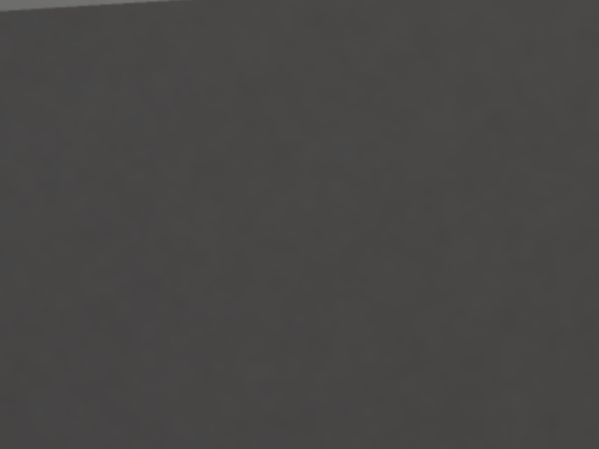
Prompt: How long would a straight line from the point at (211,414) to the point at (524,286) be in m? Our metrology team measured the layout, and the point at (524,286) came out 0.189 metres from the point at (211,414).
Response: 0.189

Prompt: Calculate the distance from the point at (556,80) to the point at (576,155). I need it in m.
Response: 0.048

